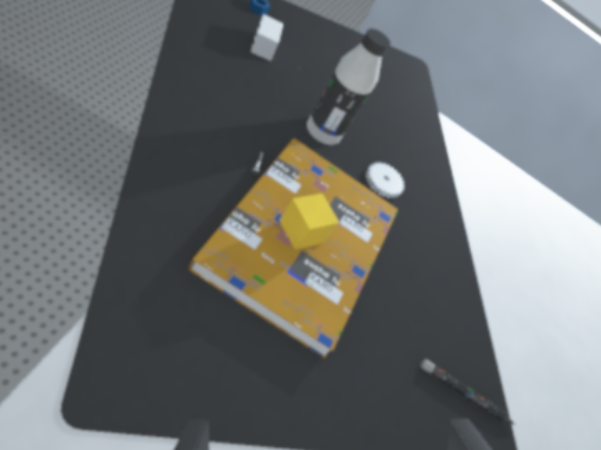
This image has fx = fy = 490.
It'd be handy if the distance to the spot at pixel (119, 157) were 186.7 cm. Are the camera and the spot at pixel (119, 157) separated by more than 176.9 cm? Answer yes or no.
No
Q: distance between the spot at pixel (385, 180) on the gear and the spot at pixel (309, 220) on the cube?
20 cm
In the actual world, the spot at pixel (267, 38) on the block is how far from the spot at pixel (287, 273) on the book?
36.2 cm
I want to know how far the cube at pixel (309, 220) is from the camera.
47.7 cm
